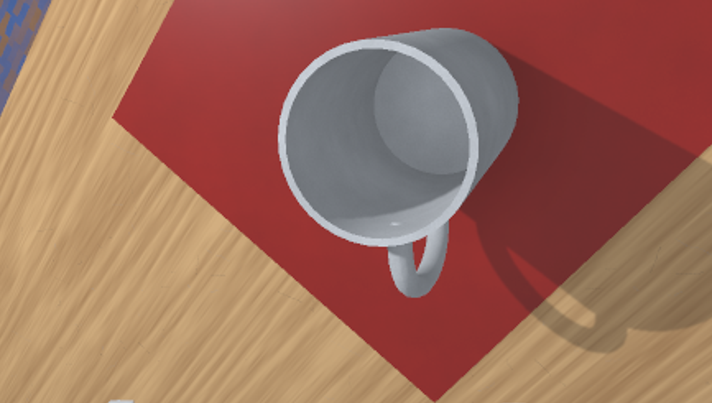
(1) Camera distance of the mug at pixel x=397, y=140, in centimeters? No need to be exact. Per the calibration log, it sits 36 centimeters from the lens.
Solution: 36 centimeters.
